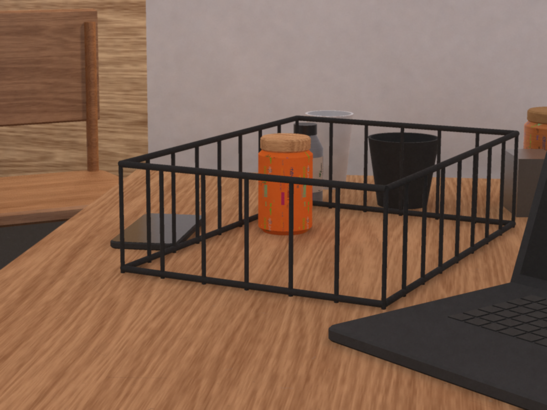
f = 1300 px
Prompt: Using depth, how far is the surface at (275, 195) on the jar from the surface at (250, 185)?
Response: 32.3 centimeters

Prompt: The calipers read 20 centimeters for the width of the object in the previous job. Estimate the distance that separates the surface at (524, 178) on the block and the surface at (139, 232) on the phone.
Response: 47.4 centimeters

